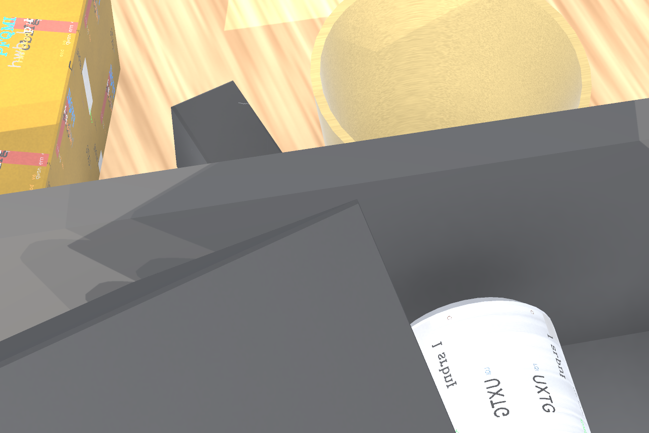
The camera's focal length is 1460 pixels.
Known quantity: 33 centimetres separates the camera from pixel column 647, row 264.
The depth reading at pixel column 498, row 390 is 29 centimetres.
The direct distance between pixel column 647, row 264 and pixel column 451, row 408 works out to 7 centimetres.
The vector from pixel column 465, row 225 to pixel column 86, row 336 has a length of 15 centimetres.
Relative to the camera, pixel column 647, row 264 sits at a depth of 33 centimetres.
